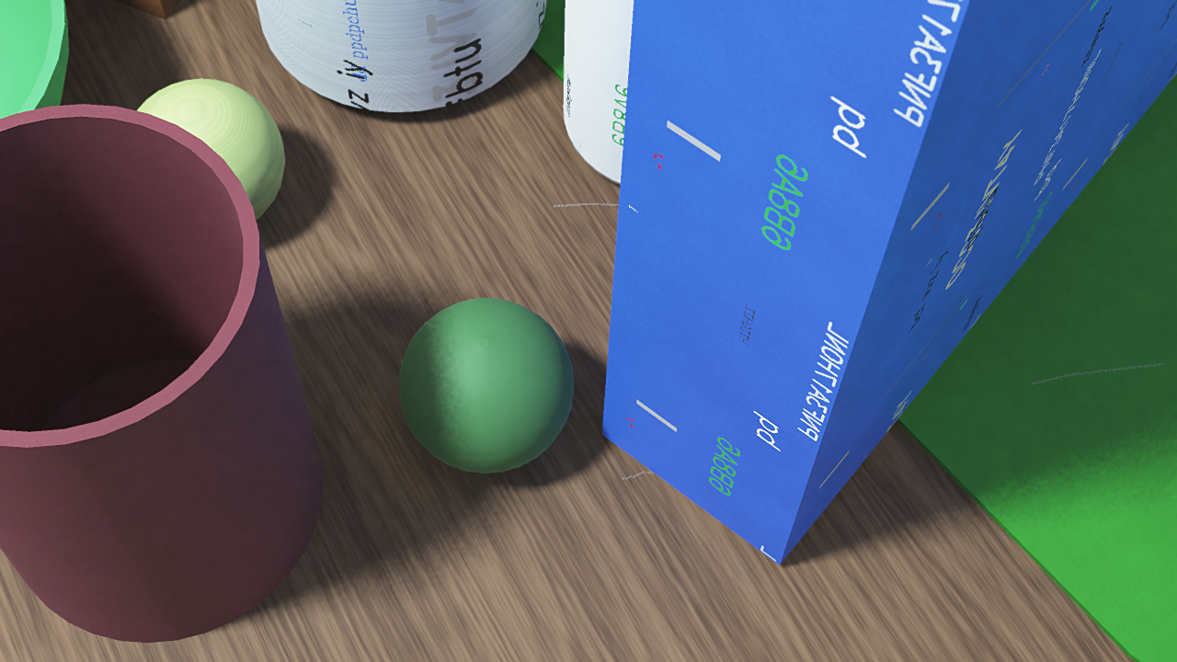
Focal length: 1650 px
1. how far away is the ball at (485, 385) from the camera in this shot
~365 mm
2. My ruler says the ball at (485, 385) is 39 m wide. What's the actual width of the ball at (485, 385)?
That 39 m doesn't fit this picture. I'd estimate 39 mm.
